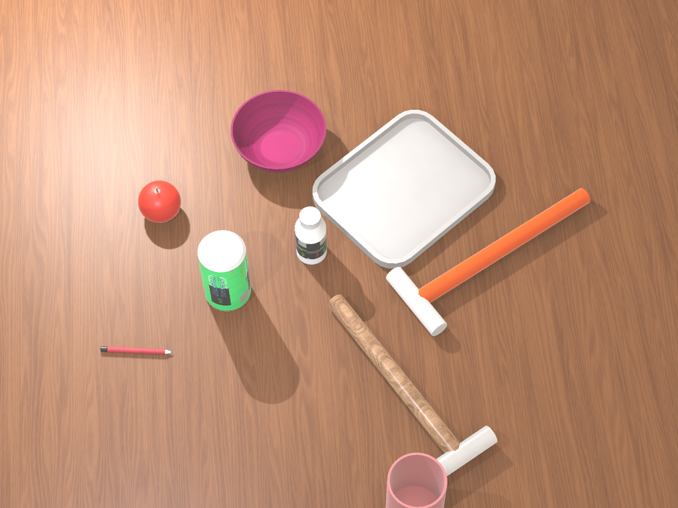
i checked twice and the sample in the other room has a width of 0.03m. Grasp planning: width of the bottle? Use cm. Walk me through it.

Distance from the camera ~ 211.1 cm
Endpoints: (295, 235), (326, 235)
Size in the image = 326 - 295 = 31 px
Focal length ~ 1500 px
Actual size = distance from the camera * size in the image / focal length = 211.1 * 31 / 1500 = 4.4 cm
